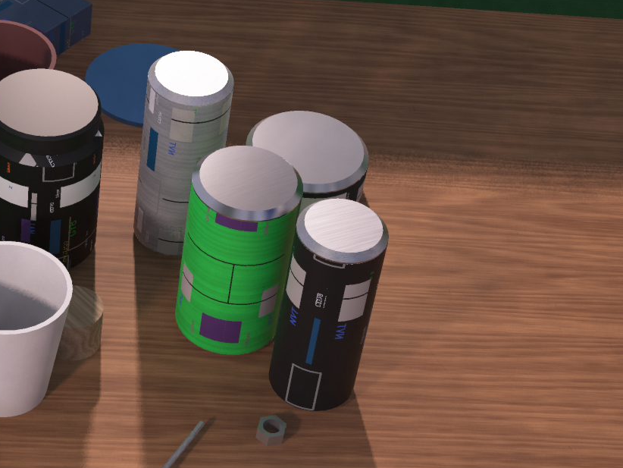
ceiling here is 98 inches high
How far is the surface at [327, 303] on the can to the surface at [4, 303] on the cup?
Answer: 7.7 inches
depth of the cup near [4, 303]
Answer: 40.5 inches
